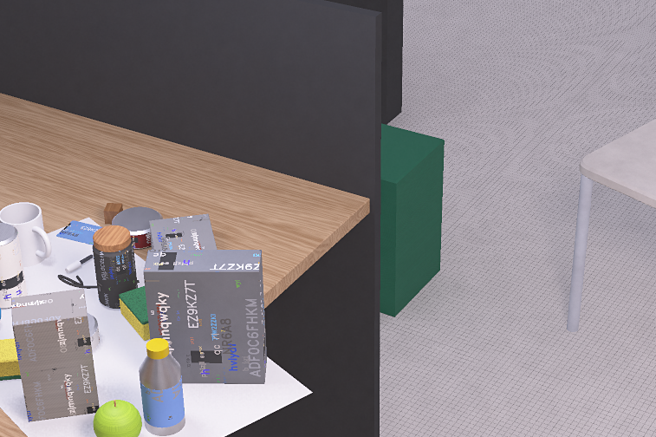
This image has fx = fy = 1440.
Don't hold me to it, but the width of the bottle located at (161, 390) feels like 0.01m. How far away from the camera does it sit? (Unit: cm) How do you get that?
Actual size ≈ 5.6 cm
Edge pixels: (140, 389), (181, 385)
Apparent size = sqrt((181 - 140)^2 + (389 - 385)^2) = 41 px
Distance from the camera = focal length * actual size / apparent size = 1440 * 5.6 / 41 = 196.7 cm
